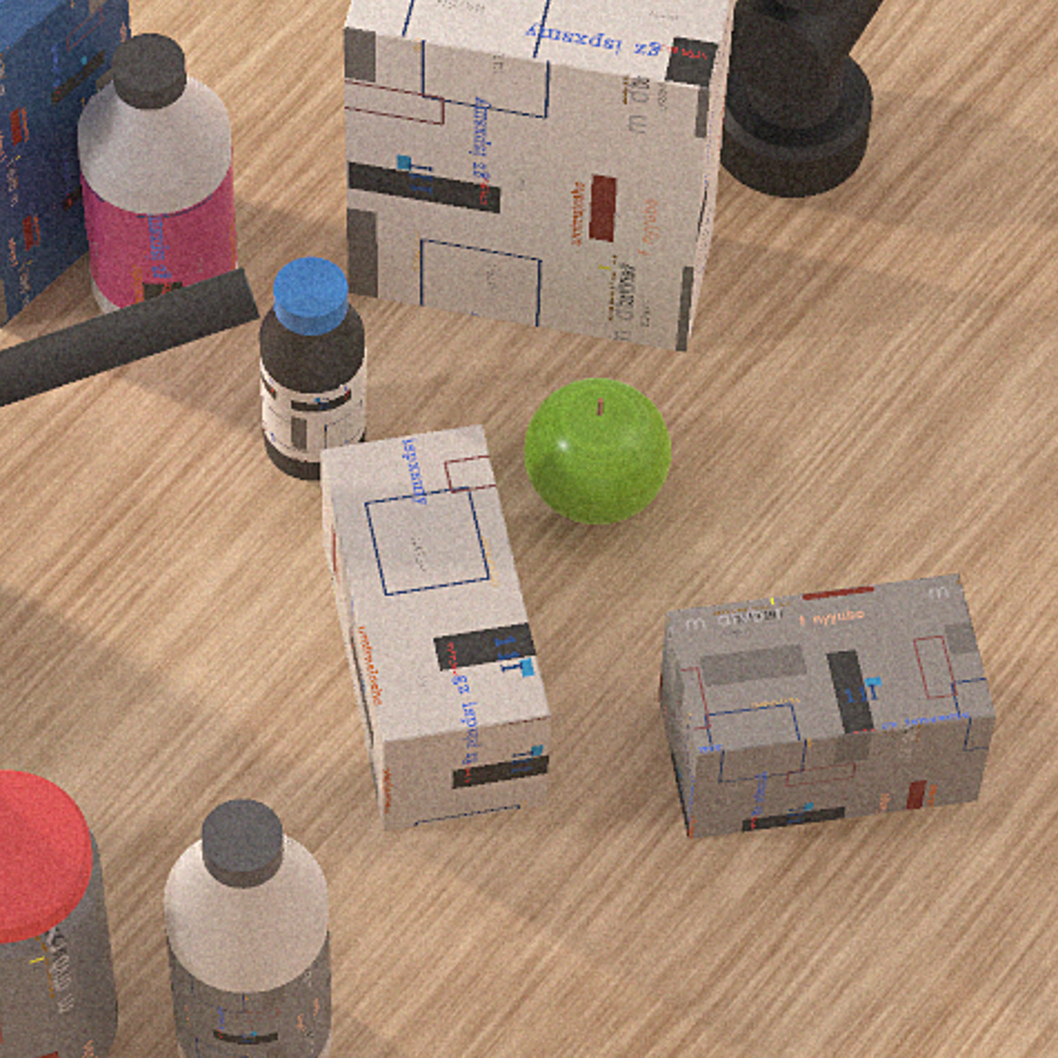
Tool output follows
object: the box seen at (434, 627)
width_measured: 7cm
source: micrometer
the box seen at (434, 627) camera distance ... 171cm.
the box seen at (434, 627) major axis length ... 15cm.
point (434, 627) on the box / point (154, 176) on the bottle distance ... 21cm.
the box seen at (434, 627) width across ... 7cm.
